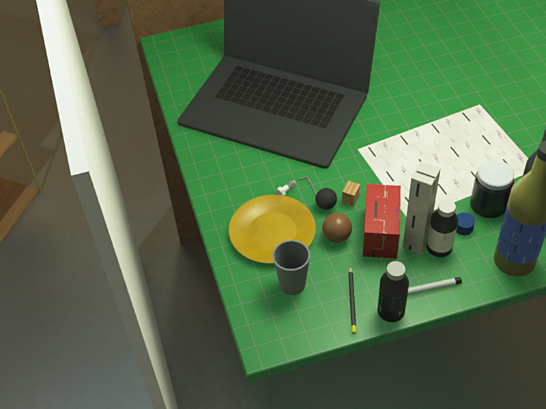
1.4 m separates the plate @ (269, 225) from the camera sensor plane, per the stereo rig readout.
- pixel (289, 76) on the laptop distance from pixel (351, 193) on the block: 0.3 m
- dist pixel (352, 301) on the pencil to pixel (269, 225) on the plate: 0.2 m
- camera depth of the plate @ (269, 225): 1.4 m
